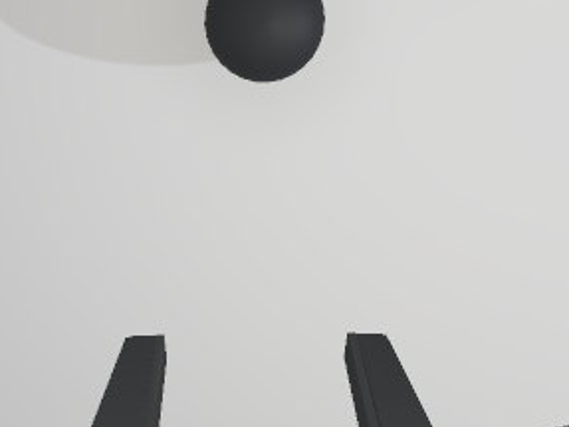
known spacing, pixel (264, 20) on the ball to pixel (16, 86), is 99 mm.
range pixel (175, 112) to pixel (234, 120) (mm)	23
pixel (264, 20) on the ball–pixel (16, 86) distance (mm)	99
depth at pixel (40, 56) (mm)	196
